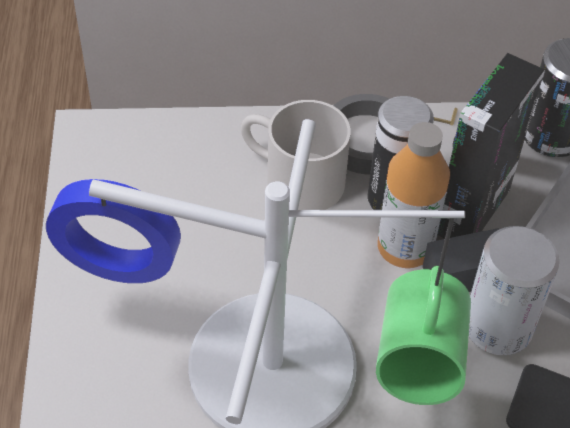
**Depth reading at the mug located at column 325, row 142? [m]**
Close to 1.148 meters.

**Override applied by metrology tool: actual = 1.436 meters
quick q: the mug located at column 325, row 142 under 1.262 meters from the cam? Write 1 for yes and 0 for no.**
0

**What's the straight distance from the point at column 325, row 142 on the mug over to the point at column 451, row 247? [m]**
I get 0.234 meters.

